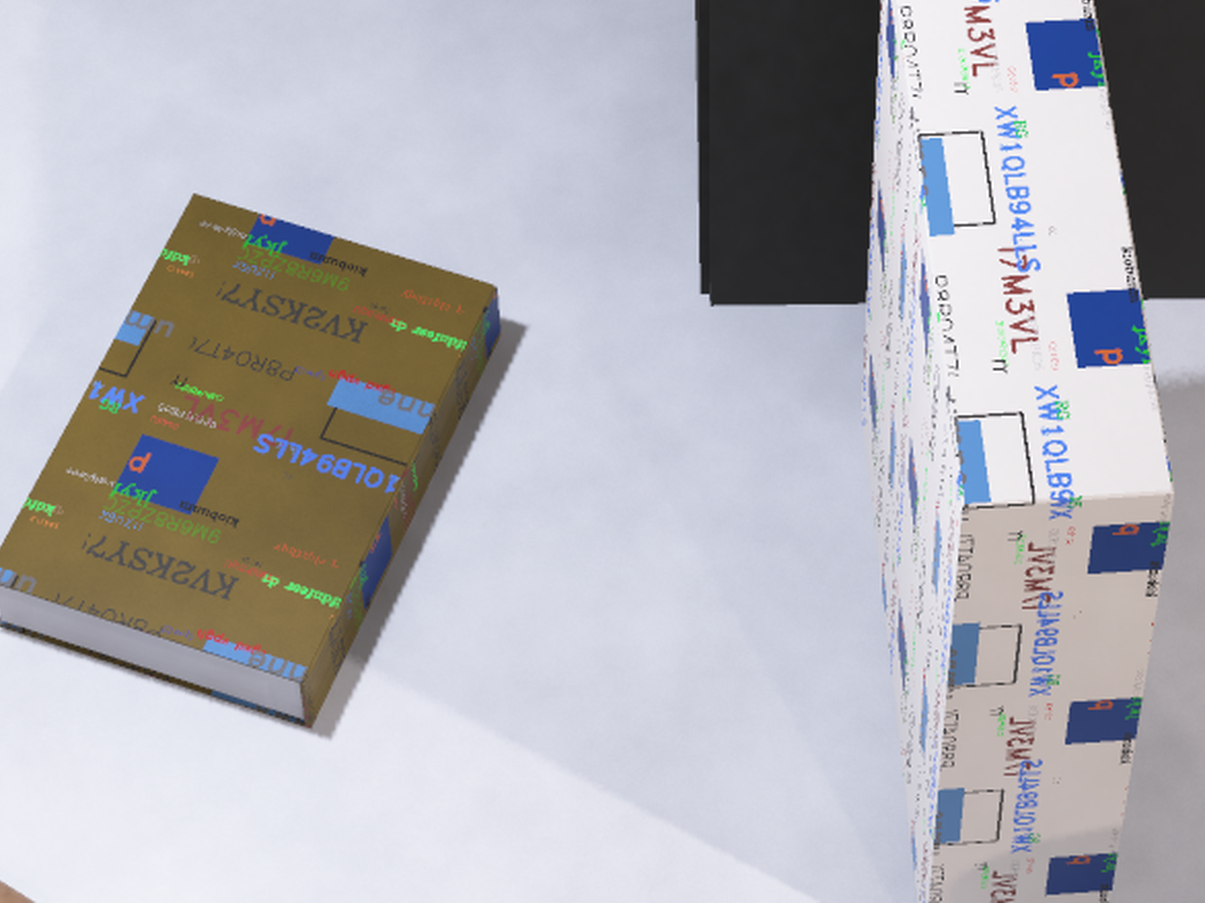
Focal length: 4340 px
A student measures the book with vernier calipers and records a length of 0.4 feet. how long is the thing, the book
0.4 feet
